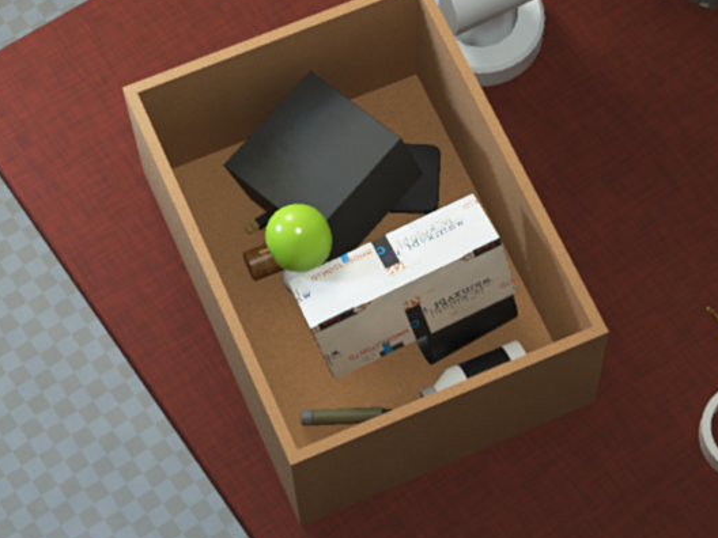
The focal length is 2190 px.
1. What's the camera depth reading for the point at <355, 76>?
The distance from the camera to the point at <355, 76> is 2.16 metres.
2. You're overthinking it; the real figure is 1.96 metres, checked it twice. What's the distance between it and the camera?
The camera depth at the point at <355, 76> is 1.96 metres.
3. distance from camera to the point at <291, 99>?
Measured from the camera, the point at <291, 99> is 1.88 metres away.
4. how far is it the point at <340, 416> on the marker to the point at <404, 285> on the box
Going straight from the point at <340, 416> on the marker to the point at <404, 285> on the box covers 0.15 metres.
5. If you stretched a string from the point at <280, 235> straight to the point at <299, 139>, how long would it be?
Between the point at <280, 235> and the point at <299, 139>, the distance is 0.13 metres.
